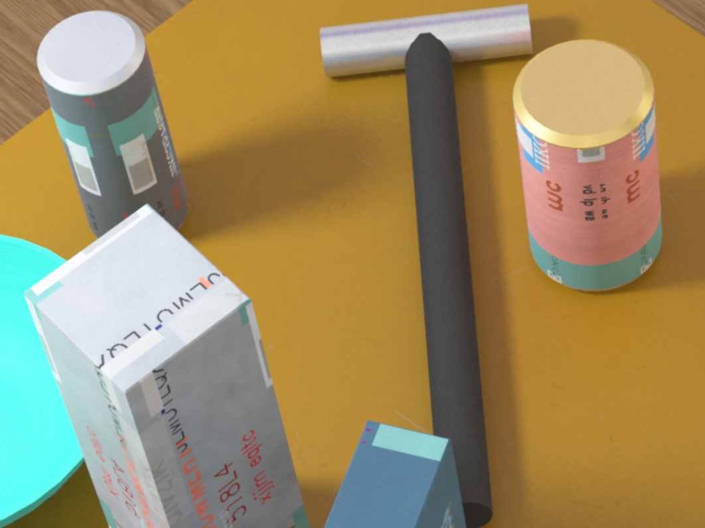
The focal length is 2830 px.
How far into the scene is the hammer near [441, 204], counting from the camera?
Around 1.419 metres.
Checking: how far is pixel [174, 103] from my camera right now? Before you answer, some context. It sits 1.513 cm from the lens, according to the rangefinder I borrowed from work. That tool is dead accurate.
I think there's been a mix-up: it looks like 1.513 metres, not 1.513 cm.
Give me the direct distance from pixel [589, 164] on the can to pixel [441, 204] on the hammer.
0.12 metres or so.
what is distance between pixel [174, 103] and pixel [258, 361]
0.352 metres or so.
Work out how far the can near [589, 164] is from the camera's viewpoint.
The depth is 1.321 metres.
